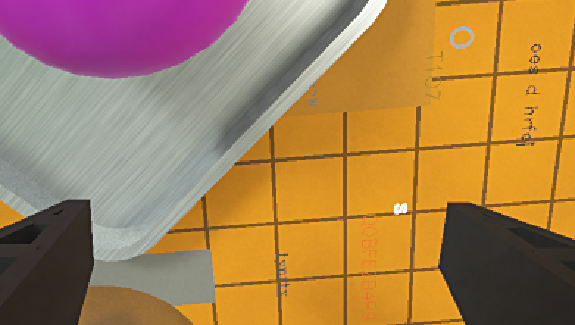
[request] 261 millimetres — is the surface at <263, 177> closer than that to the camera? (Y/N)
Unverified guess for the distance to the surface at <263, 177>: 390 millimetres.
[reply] Y
